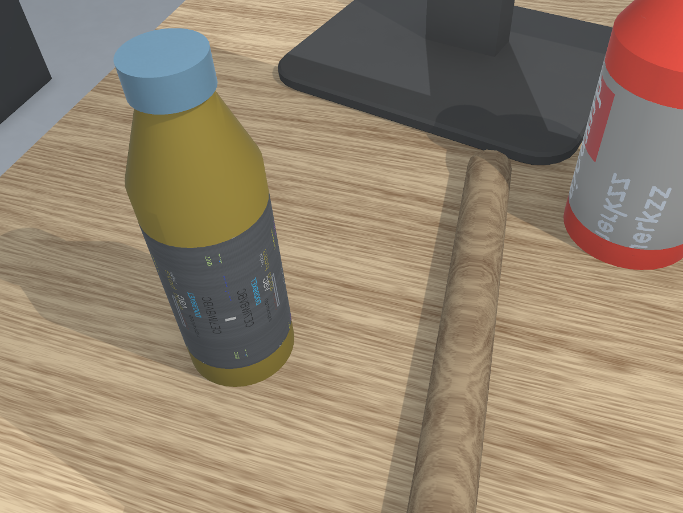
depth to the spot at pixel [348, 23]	50.8 cm
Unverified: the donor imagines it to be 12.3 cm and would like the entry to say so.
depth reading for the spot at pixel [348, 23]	50.8 cm
